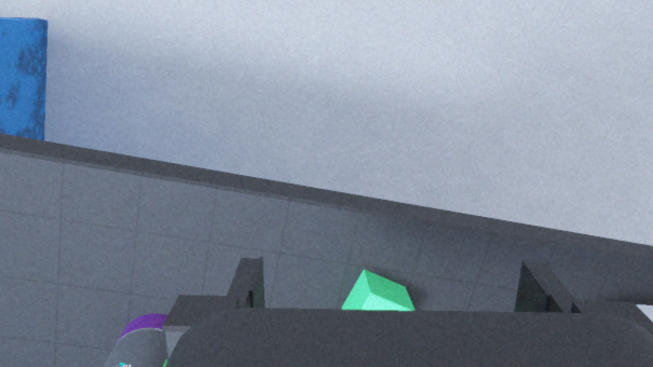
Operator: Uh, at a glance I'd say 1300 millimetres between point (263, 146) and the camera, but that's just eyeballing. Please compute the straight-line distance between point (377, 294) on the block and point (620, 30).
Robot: 966 millimetres
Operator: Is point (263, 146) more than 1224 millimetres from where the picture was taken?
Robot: No
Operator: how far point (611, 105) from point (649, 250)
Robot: 816 millimetres
